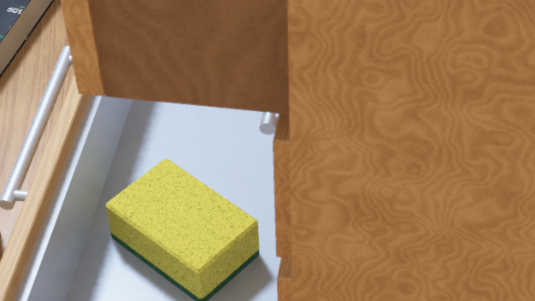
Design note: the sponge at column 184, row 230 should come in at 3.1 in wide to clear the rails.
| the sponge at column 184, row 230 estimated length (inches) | 4.1 |
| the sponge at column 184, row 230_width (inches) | 2.8 |
